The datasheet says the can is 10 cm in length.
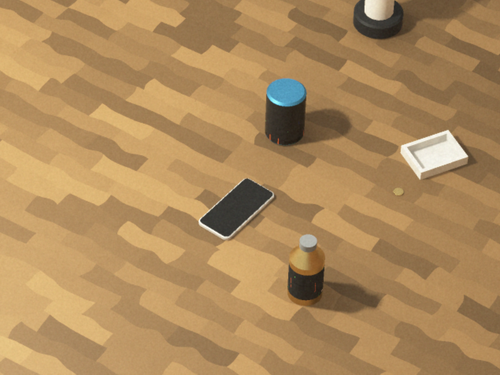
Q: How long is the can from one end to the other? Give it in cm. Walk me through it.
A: Actual size ≈ 10.0 cm (given)
So the length is 10.0 cm.
